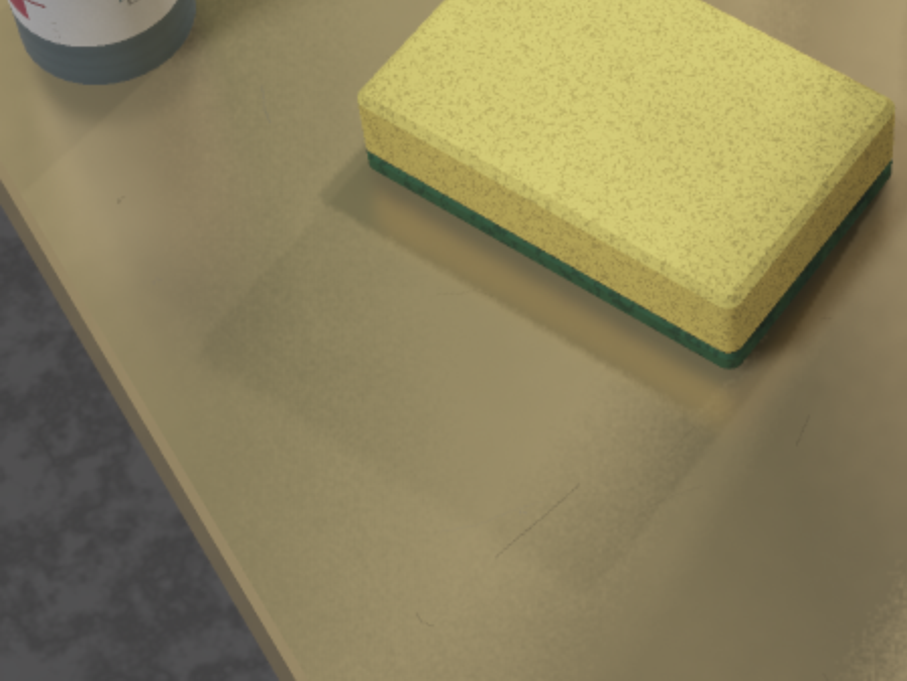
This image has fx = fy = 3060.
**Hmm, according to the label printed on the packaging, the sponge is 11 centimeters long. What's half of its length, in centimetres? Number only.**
5.5

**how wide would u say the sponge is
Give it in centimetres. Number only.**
7.4

